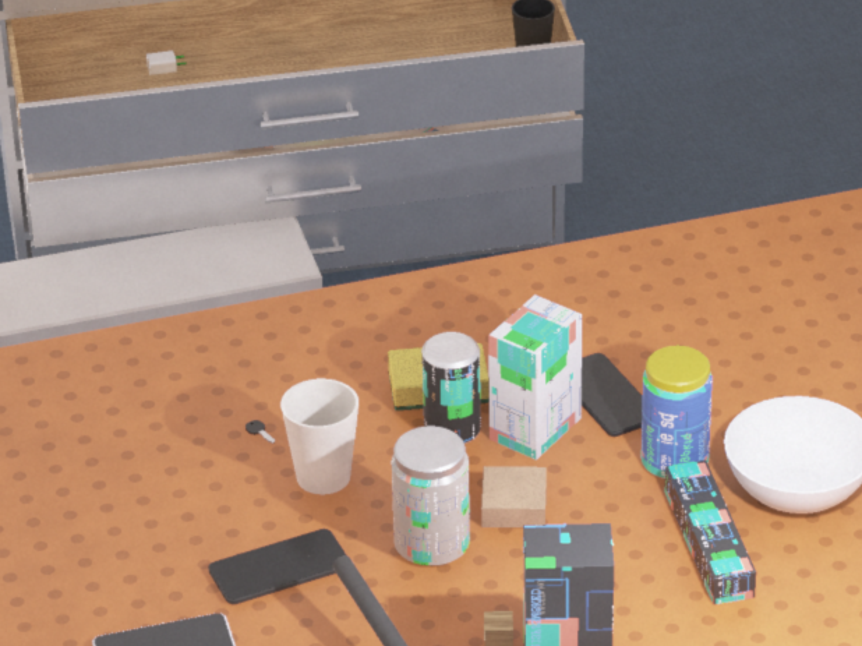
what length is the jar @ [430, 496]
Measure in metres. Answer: close to 0.16 m
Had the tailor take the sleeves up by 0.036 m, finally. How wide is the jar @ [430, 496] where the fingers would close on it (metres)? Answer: I'd estimate 0.08 m.
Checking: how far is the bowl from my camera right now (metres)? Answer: It's roughly 3.99 m from the lens.
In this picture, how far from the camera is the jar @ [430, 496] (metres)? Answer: I'd say 3.79 m.
